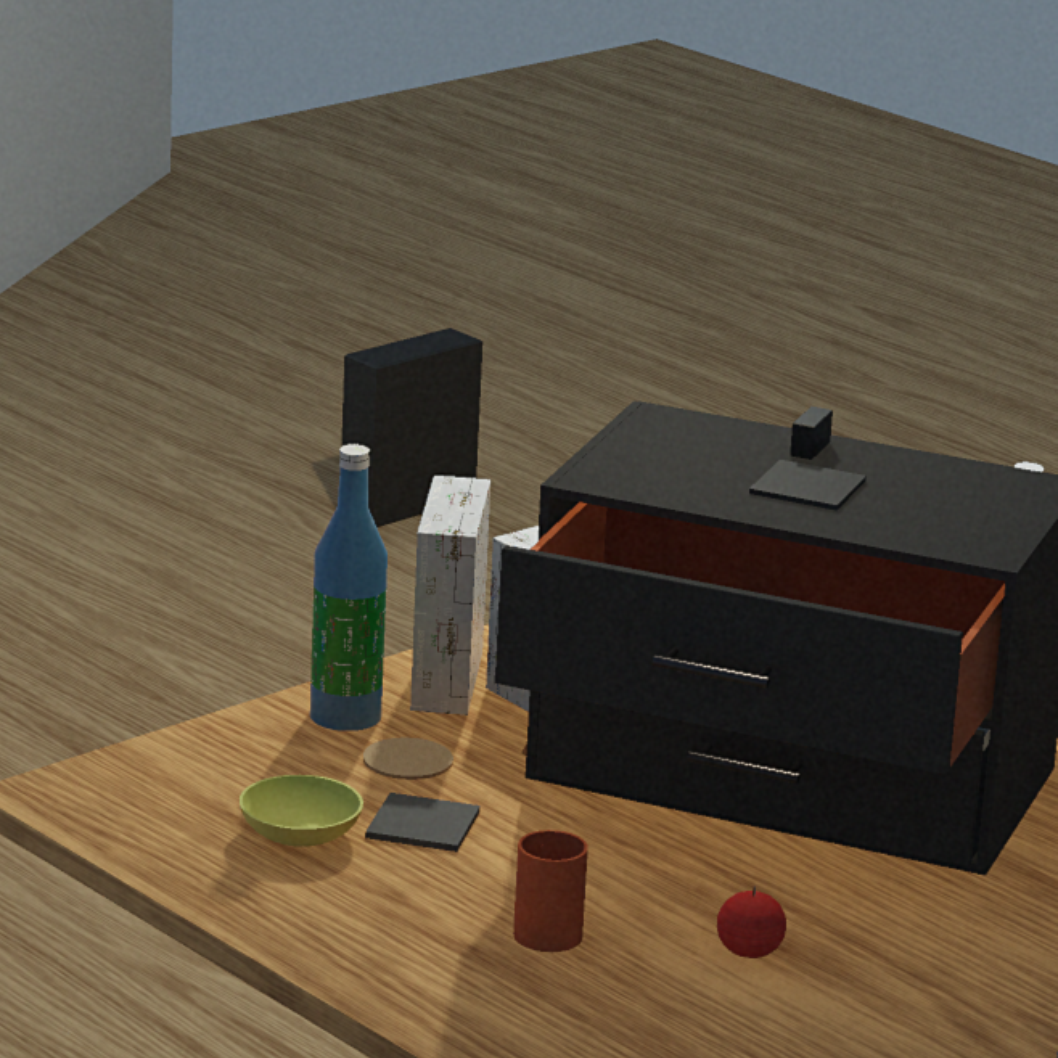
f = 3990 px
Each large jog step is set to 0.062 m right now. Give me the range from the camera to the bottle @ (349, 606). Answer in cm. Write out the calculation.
Actual span ≈ 30.8 cm
Edges: (345, 730), (354, 446)
Span in the image = √((354 - 345)² + (730 - 446)²) = 284 px
Depth = focal length · actual span / span in the image = 3990 · 30.8 / 284 = 432.7 cm
